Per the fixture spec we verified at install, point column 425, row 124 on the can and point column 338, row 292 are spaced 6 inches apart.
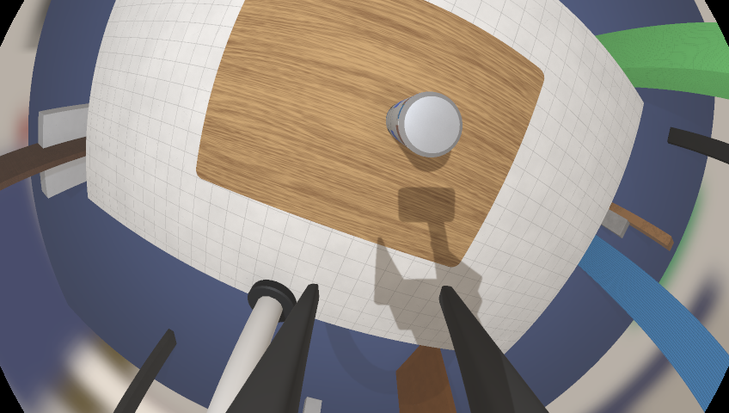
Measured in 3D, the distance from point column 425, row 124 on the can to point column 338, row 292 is 6 inches.
